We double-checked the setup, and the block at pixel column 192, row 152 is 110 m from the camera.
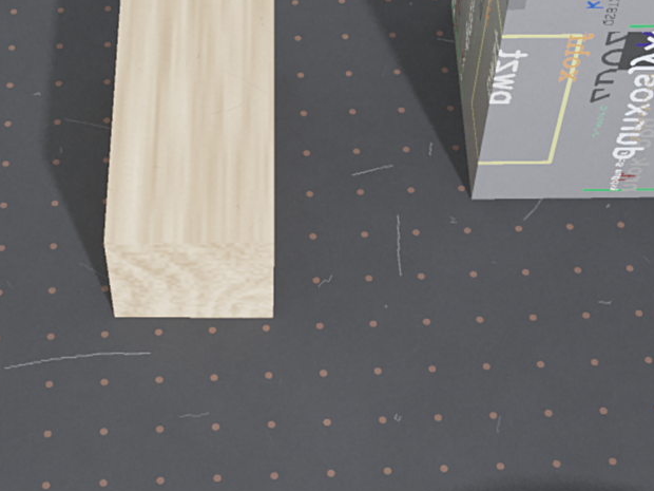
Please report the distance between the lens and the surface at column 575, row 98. 0.428 m
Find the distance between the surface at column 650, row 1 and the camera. 0.397 m
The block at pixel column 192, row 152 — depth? Roughly 0.426 m. The 110 m figure must have the wrong number or unit.
